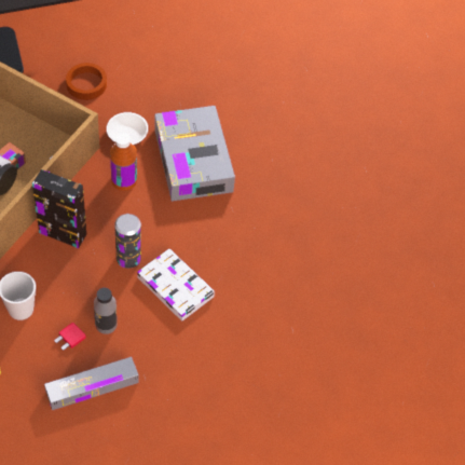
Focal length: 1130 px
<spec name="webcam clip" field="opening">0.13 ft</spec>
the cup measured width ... 0.2 ft
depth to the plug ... 7.6 ft
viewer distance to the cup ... 7.7 ft
